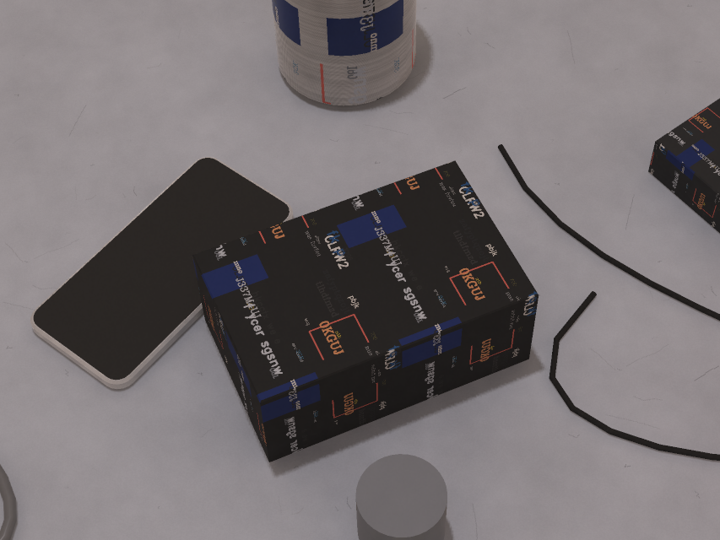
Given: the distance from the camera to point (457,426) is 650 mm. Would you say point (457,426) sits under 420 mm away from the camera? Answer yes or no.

no

